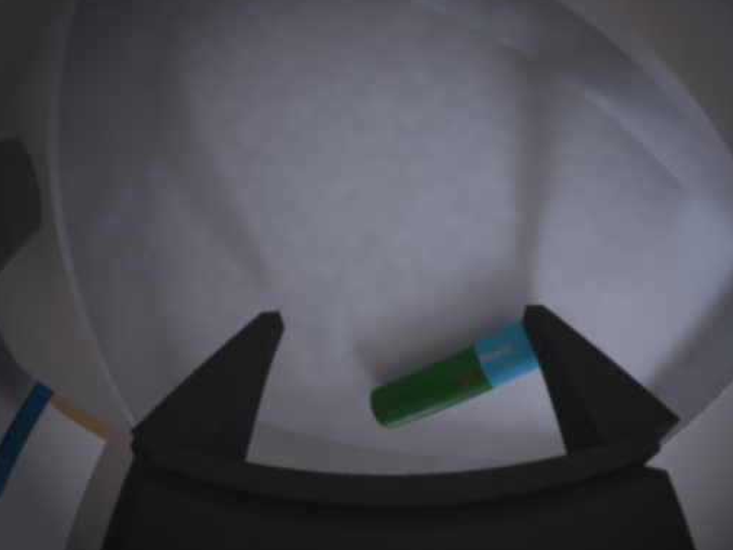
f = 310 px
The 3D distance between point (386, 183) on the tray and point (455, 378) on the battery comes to 7 centimetres.
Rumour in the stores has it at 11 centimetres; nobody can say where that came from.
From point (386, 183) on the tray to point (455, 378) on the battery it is 7 centimetres.
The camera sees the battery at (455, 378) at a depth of 10 centimetres.
